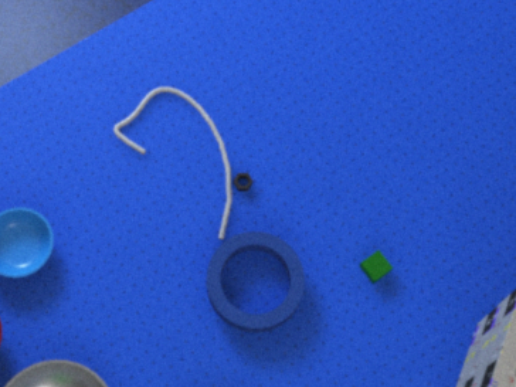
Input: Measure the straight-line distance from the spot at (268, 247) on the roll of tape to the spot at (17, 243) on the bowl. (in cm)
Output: 27.9 cm
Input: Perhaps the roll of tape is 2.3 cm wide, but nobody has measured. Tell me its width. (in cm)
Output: 10.4 cm
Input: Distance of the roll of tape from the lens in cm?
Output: 118.4 cm
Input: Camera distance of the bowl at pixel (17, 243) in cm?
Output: 120.8 cm
